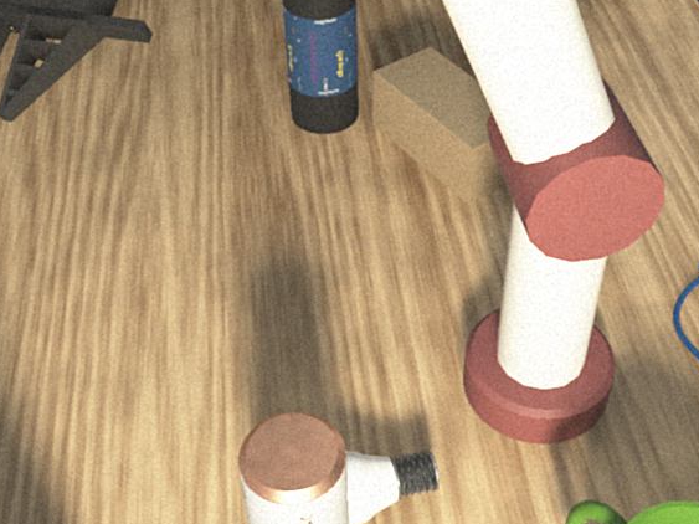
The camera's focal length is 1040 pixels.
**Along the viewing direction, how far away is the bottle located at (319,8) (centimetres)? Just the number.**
80.6

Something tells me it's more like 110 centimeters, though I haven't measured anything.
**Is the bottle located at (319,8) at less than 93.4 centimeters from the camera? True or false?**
true

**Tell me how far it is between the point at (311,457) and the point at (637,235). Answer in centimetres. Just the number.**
20.8

